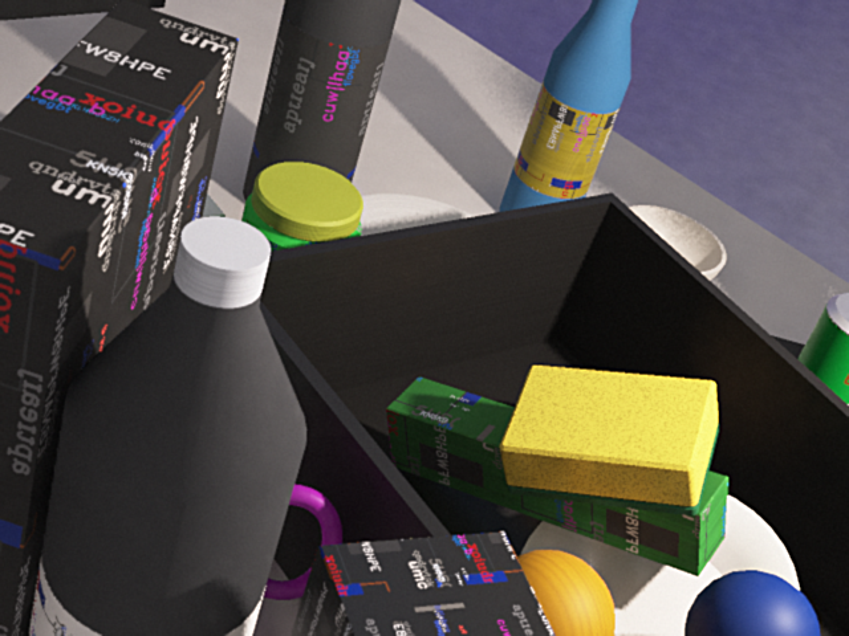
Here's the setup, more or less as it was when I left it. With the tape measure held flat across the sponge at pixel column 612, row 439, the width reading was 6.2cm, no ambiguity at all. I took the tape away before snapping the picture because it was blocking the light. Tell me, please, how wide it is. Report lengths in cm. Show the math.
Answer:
True size = 6.2 cm (your figure)
There's nothing to calculate: the width is 6.2 cm.
